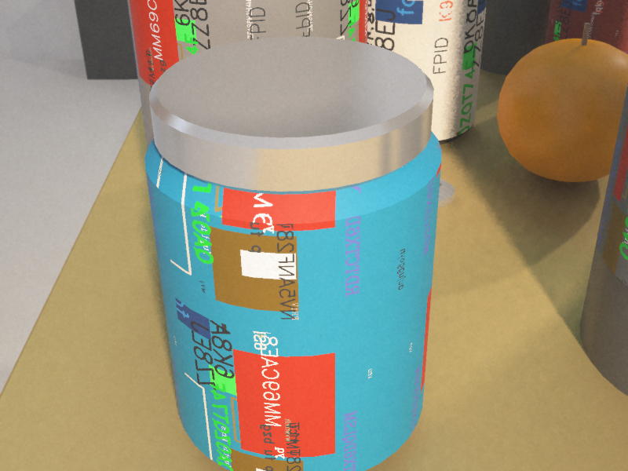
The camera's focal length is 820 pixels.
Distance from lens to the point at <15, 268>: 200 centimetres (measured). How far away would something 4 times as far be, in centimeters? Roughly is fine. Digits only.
800

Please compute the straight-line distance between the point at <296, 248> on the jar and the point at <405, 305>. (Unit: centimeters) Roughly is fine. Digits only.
4

